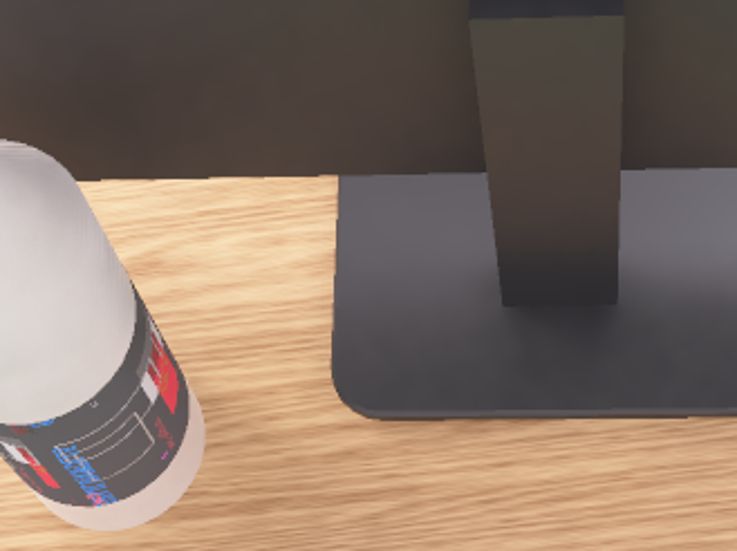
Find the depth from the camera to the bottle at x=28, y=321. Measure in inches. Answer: 27.6
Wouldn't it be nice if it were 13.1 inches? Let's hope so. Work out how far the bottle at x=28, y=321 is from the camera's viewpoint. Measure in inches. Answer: 27.6
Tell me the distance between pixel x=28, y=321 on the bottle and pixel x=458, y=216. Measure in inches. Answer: 11.9
